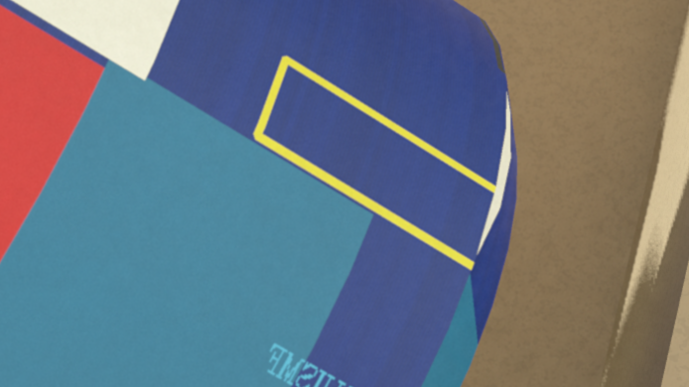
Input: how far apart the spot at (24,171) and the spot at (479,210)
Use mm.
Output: 41 millimetres
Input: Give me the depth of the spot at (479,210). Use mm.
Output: 191 millimetres
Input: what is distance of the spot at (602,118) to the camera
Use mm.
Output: 351 millimetres
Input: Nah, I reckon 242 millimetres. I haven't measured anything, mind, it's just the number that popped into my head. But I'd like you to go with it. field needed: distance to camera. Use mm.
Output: 351 millimetres
